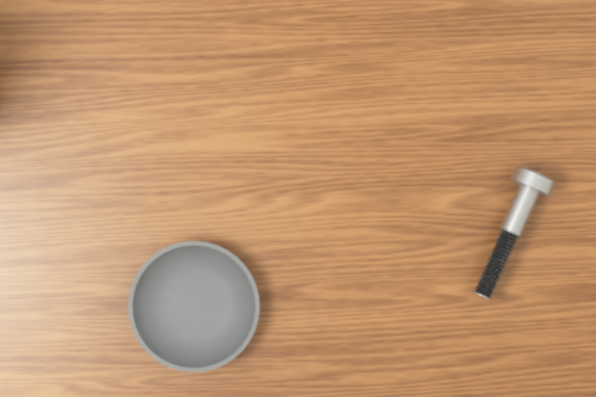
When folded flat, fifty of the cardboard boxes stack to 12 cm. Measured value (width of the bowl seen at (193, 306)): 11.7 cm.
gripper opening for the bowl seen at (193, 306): 11.7 cm
